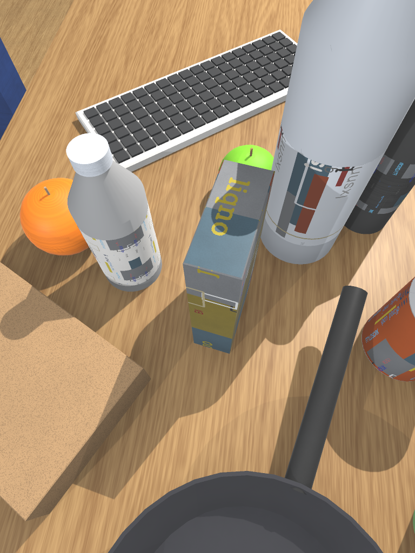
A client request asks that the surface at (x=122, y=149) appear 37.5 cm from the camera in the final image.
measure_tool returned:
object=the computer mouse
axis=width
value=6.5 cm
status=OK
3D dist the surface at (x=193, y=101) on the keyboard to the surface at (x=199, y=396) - 39.5 cm.
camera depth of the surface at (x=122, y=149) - 48.4 cm.
